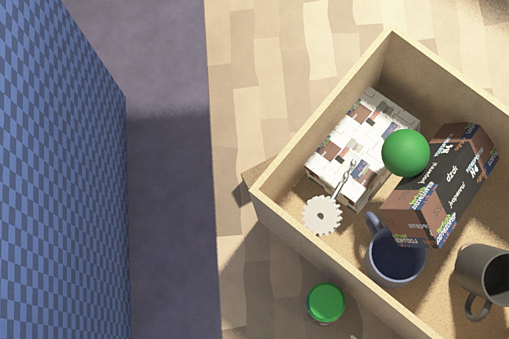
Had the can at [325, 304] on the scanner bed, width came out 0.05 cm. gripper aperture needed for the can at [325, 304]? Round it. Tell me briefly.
That 0.05 cm doesn't fit this picture. I'd estimate 0.05 meters.
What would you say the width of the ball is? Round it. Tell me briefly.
roughly 0.06 meters
